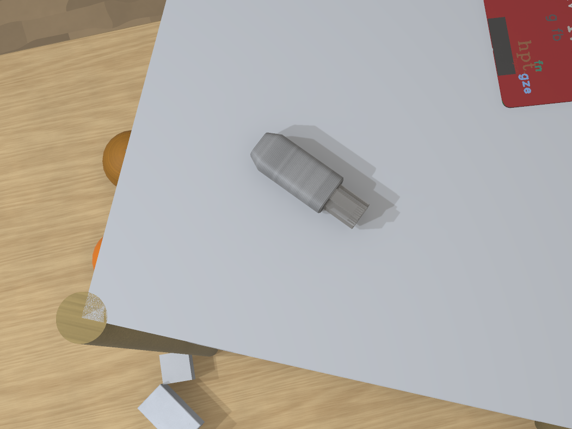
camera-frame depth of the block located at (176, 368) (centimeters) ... 80
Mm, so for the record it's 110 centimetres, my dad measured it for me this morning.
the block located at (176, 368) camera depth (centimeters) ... 110
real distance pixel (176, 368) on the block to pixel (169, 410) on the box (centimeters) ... 7
